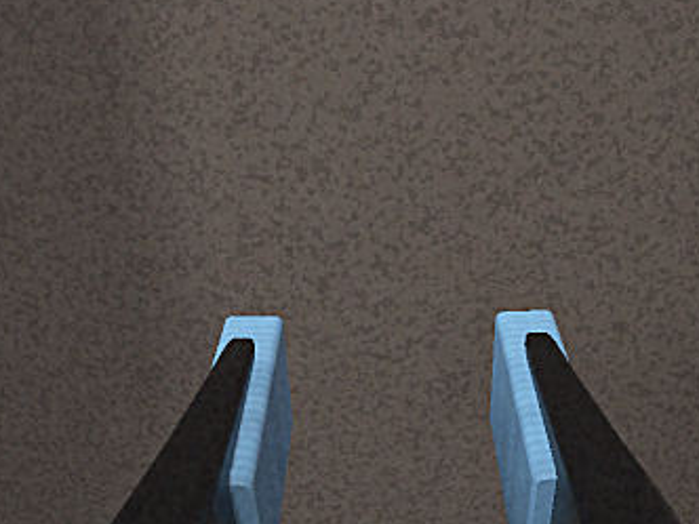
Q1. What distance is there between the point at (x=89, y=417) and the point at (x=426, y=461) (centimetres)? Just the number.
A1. 7.5

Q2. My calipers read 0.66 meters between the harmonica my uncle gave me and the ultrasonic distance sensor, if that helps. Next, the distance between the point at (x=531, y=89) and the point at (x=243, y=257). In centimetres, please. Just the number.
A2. 6.2

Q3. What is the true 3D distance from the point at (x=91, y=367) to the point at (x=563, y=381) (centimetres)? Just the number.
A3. 11.4

